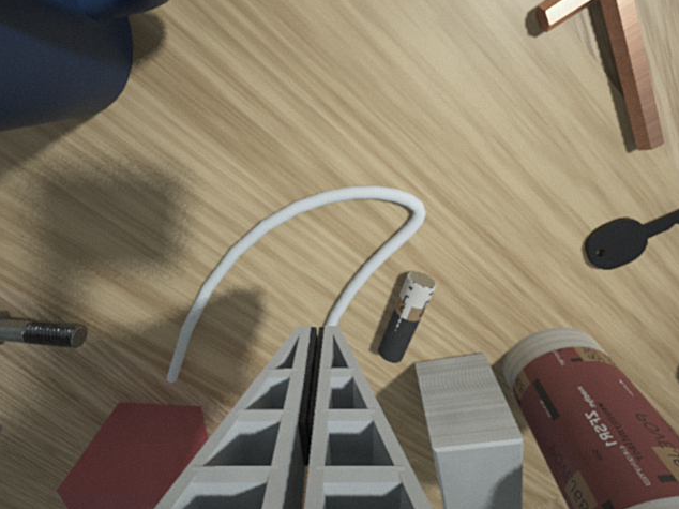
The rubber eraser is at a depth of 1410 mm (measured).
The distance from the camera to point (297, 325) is 193 mm.
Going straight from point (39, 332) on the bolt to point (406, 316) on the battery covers 193 mm.
